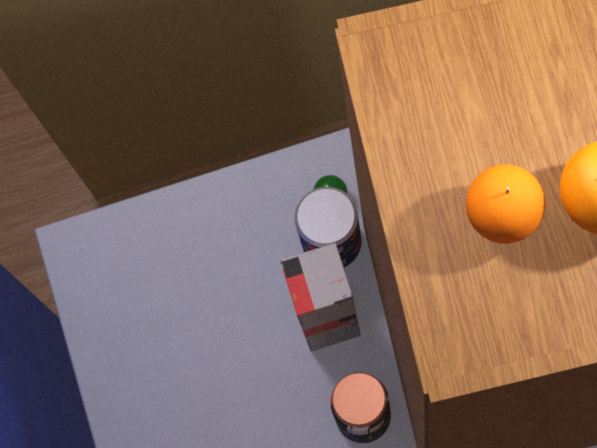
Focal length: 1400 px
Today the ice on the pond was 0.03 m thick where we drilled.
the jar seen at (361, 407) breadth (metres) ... 0.06
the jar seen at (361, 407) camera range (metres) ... 1.56
